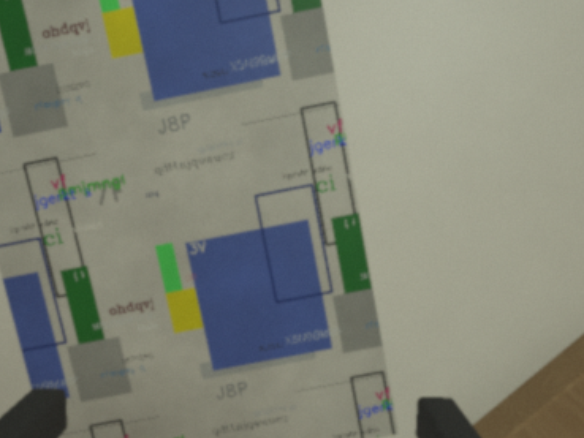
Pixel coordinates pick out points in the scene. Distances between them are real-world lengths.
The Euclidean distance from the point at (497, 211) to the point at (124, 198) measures 0.213 meters.
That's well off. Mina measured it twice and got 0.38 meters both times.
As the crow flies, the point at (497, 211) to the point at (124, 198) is 0.38 meters.
